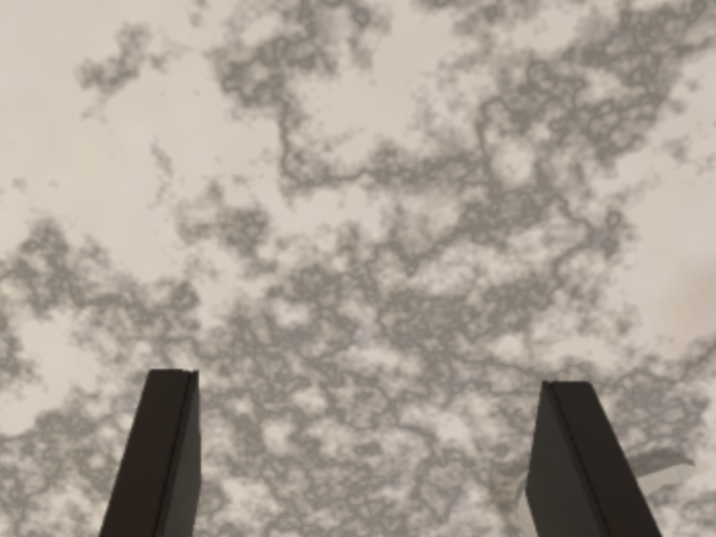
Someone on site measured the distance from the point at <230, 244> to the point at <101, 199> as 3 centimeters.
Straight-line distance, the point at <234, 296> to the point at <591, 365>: 8 centimeters.
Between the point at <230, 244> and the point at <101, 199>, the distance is 3 centimeters.
